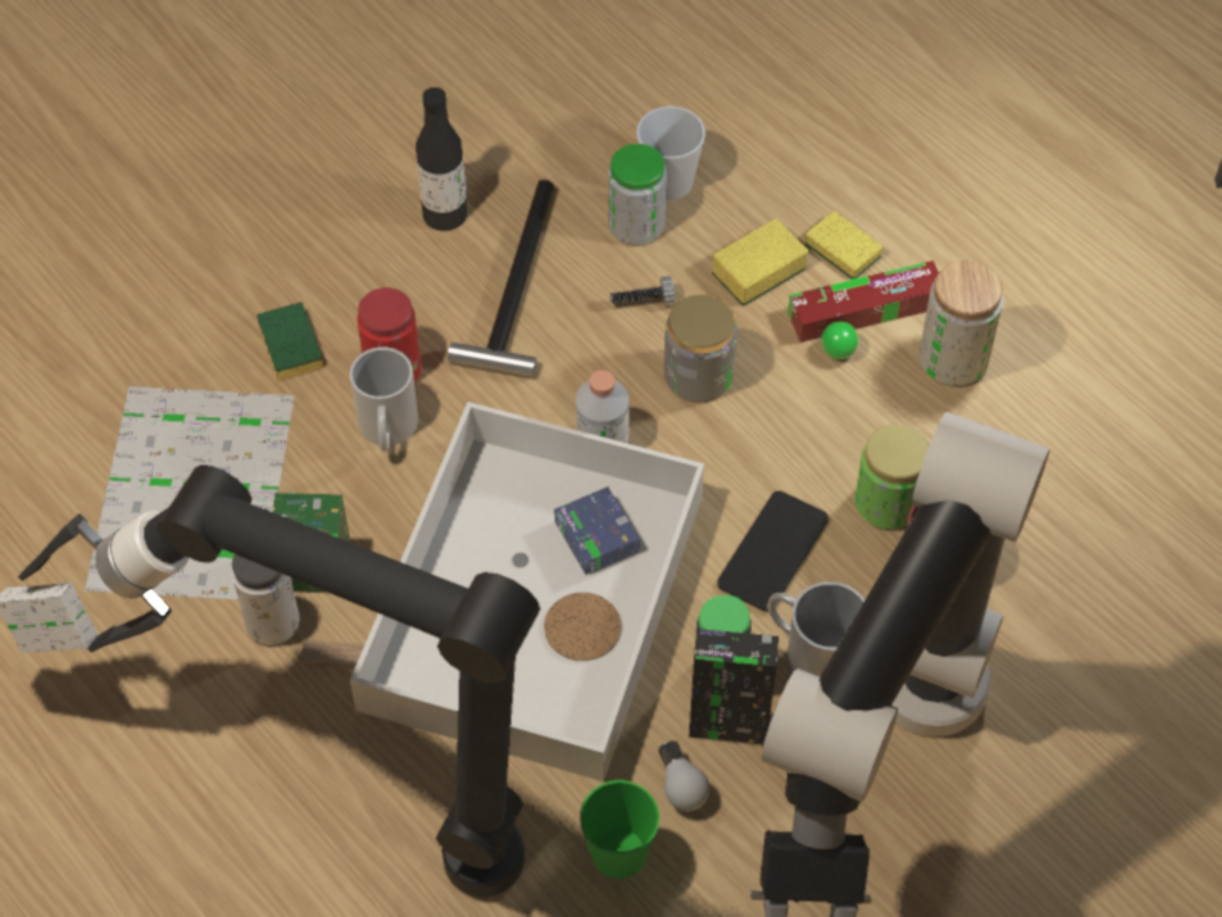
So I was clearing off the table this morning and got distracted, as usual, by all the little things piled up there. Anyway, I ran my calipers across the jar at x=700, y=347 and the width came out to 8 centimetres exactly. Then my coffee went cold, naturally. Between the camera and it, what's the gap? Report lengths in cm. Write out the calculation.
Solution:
Real size = 8.0 cm, as given
Edge pixels: (665, 346), (736, 349)
Size in the image = √((736 − 665)² + (349 − 346)²) = 71 px
Focal length ≈ 2330 px
Depth = focal length × real size / size in the image = 2330 × 8.0 / 71 = 262.5 cm
